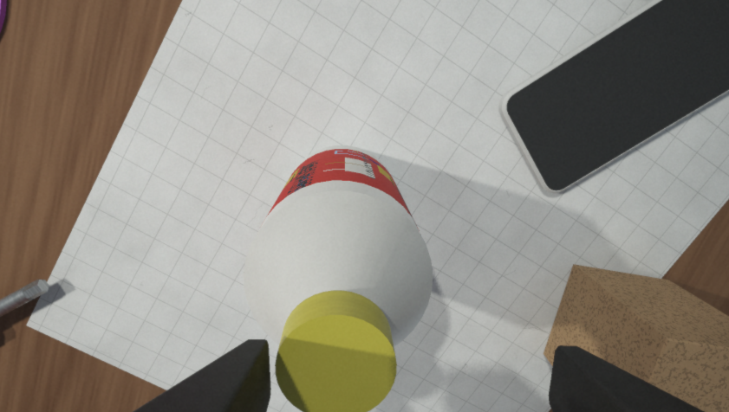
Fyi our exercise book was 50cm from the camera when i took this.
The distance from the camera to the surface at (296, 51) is 24.2cm.
